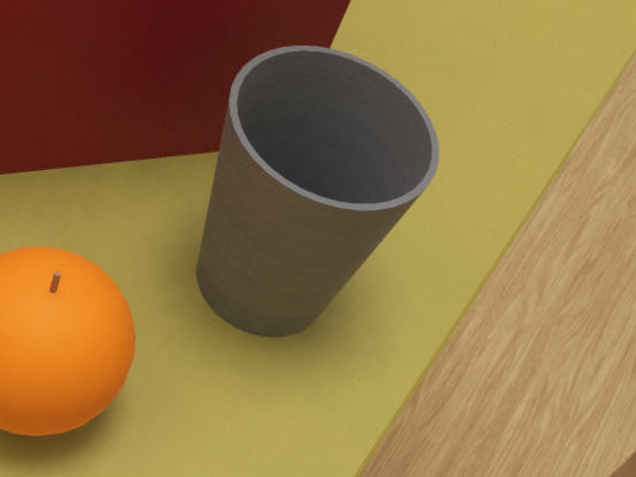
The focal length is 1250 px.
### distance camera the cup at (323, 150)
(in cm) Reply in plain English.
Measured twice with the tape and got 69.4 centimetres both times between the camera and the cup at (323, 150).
69.4 centimeters, going by the figure you gave.

